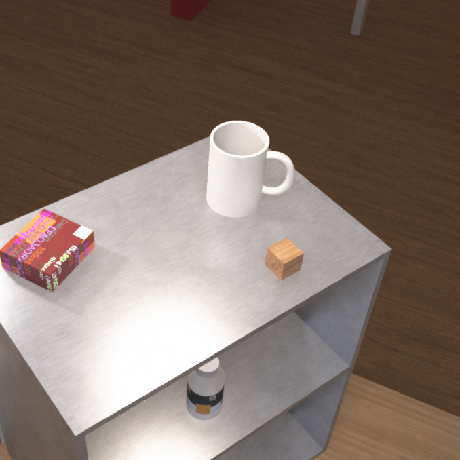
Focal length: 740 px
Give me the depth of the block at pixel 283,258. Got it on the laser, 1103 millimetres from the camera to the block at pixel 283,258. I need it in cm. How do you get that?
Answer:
Distance from the camera = 110.3 cm, as given
No estimate is needed, so the answer is 110.3 cm.
